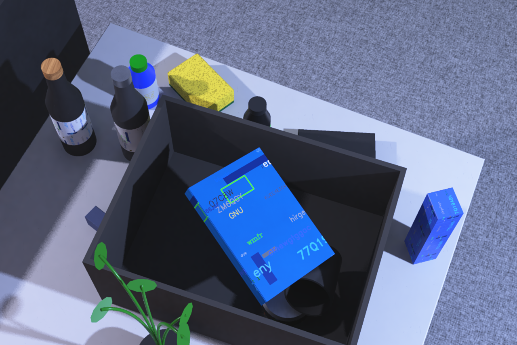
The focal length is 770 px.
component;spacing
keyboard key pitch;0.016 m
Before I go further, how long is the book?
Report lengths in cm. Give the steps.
Distance ~ 112.1 cm
Endpoints: (220, 169), (298, 279)
Size in pixels = sqrt((298 - 220)**2 + (279 - 169)**2) = 135 px
True size = distance * size in pixels / focal length = 112.1 * 135 / 770 = 19.7 cm
